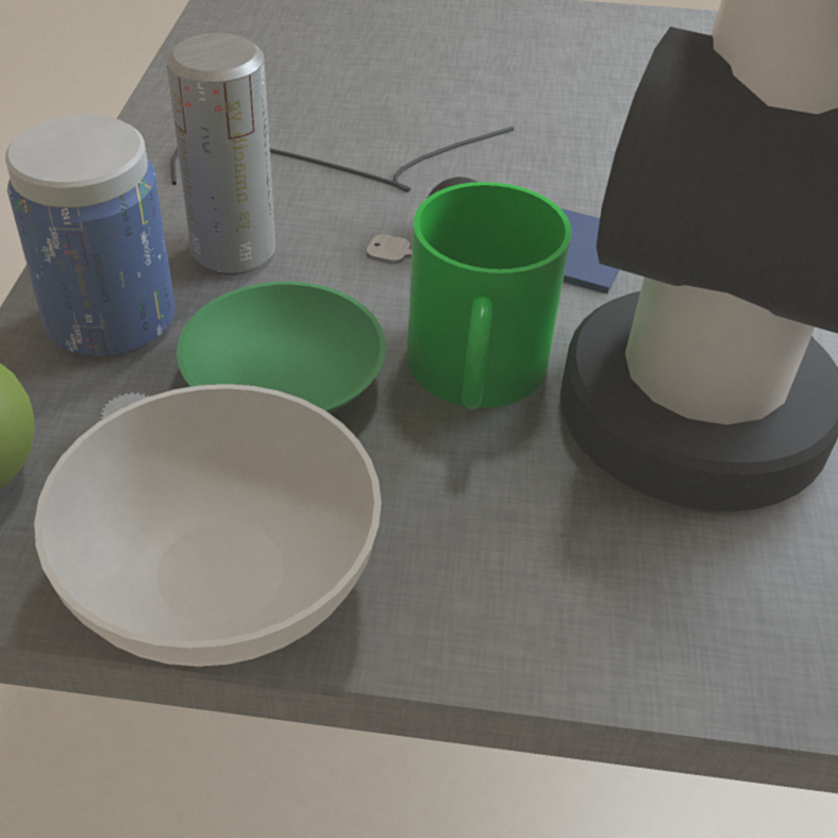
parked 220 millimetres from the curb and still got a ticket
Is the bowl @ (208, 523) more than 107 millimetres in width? Yep.
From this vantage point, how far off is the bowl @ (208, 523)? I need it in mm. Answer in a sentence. The camera depth at the bowl @ (208, 523) is 506 millimetres.
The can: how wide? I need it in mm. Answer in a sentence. The true width of the can is 51 millimetres.
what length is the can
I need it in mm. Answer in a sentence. The overall length of the can works out to 139 millimetres.
